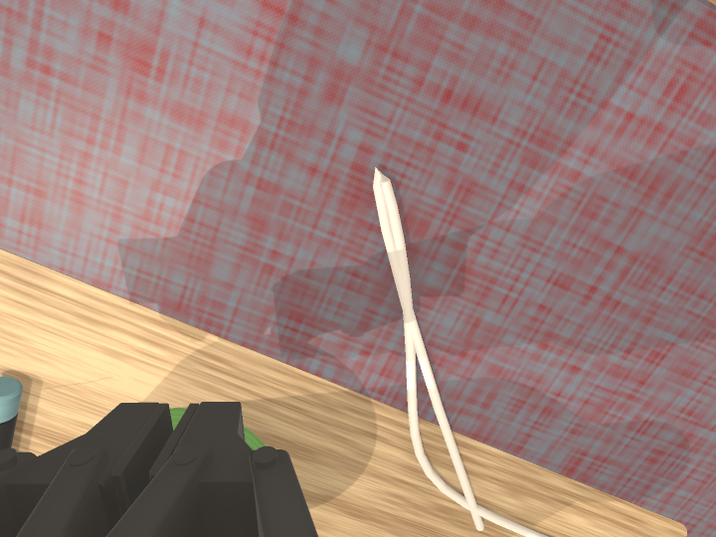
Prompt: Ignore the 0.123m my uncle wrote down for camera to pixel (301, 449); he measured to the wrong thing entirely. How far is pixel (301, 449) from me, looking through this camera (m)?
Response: 0.169m

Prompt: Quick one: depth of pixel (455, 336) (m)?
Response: 0.153m

